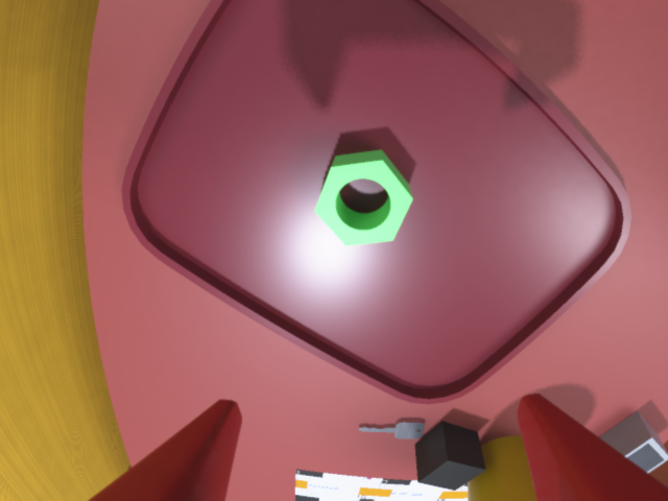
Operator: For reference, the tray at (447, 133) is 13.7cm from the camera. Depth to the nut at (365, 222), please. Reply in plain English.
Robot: Depth: 14.7cm.
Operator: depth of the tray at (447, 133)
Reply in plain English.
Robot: The stated value is 13.7cm.
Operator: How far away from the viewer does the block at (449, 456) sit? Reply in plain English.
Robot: 19.3cm.
